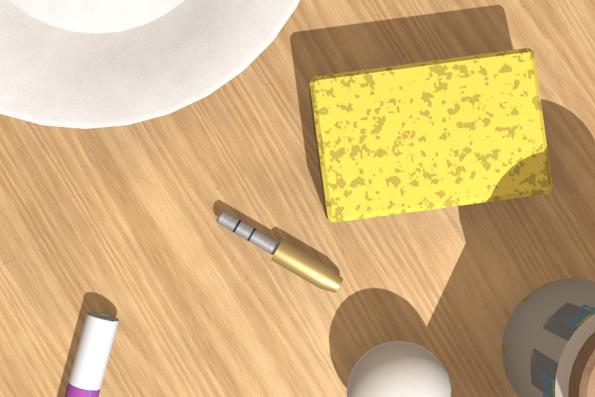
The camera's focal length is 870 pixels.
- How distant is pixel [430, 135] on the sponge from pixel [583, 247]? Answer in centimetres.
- 9.3 cm
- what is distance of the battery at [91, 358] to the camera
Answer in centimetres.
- 37.9 cm
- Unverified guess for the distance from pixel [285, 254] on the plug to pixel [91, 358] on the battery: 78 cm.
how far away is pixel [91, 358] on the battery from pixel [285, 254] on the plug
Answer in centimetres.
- 9.6 cm
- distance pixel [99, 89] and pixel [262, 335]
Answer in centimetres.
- 13 cm
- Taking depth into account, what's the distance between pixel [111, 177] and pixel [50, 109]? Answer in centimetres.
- 4.2 cm
